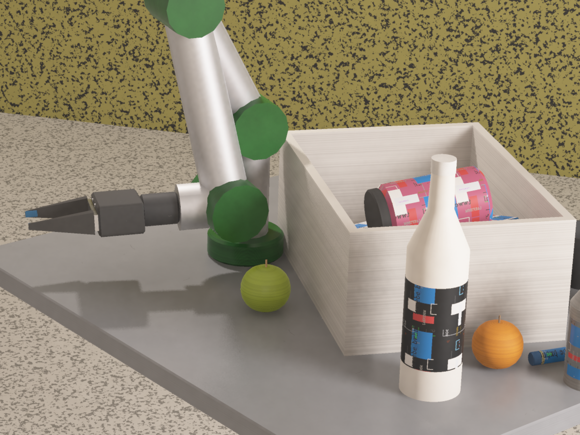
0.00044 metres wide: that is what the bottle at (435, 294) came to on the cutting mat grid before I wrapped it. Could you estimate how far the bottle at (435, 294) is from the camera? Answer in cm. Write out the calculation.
0.00044 metres can't be right, so I'll go by the picture.
Real span ≈ 7.6 cm
Endpoints: (405, 276), (468, 279)
Span in the image = √((468 − 405)² + (279 − 276)²) = 63 px
Focal length ≈ 1840 px
Depth = focal length × real span ÷ span in the image = 1840 × 7.6 ÷ 63 = 222.0 cm
